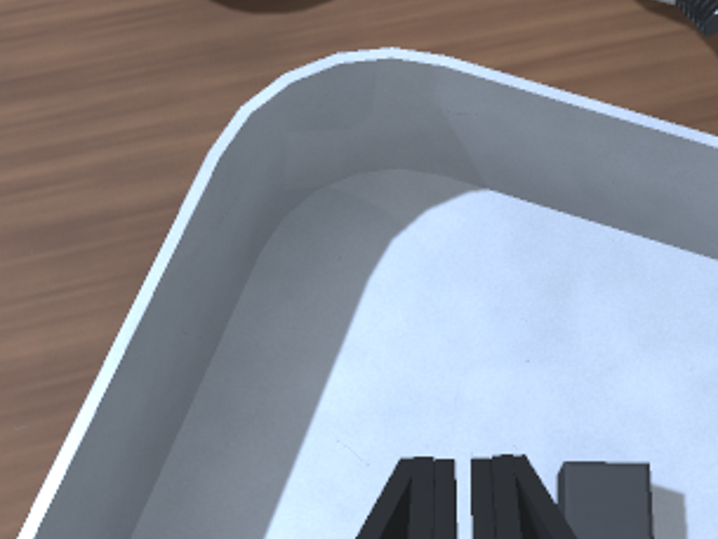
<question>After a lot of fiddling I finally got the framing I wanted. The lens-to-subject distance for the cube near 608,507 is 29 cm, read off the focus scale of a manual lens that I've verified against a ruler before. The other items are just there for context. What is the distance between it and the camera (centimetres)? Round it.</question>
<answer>29</answer>
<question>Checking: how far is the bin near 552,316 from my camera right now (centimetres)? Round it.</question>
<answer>34</answer>
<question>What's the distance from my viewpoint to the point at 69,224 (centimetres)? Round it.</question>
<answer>37</answer>
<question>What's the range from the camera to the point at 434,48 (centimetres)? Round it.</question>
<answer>39</answer>
